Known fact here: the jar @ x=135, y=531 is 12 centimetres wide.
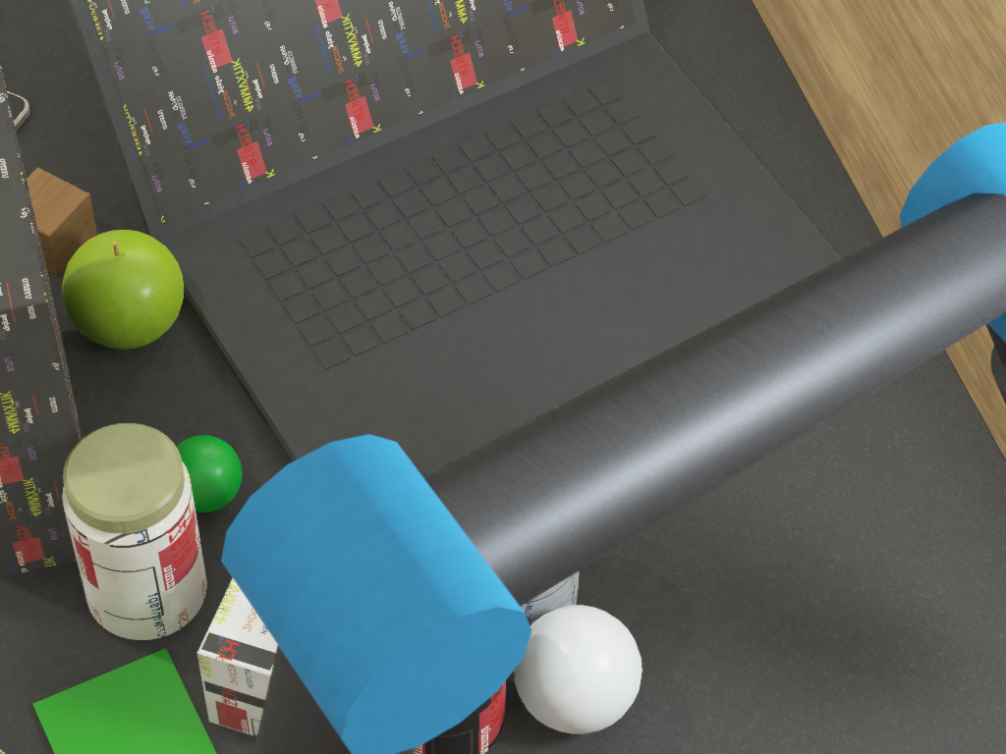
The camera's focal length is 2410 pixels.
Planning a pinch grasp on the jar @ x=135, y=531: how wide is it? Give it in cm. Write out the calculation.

True span ≈ 12.0 cm (your figure)
So the width is 12.0 cm.
